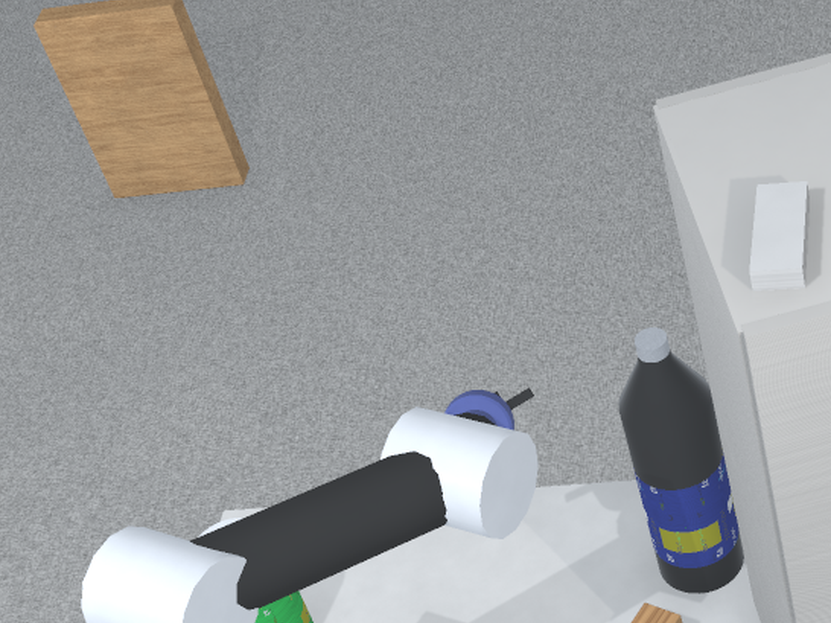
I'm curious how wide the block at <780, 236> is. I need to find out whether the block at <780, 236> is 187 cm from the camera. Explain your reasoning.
Depth ≈ 121.8 cm
Edges: (752, 234), (807, 237)
Span in pixels = √((807 − 752)² + (237 − 234)²) = 55 px
Focal length ≈ 1800 px
True span = depth × span in pixels ÷ focal length = 121.8 × 55 ÷ 1800 = 3.7 cm
